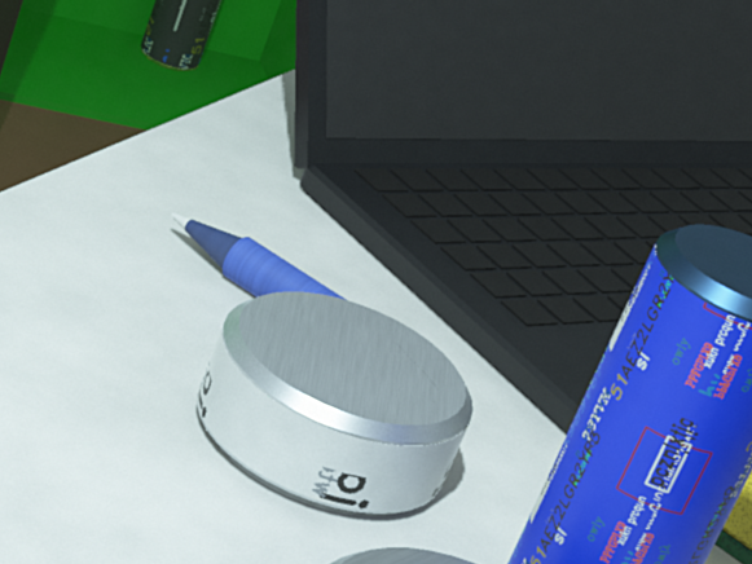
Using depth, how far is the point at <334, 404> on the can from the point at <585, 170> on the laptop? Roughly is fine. 0.33m
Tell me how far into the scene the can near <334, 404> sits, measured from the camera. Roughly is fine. 0.8m
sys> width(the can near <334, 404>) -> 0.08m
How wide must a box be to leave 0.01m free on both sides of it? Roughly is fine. 0.1m
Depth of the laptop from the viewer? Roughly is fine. 1.05m
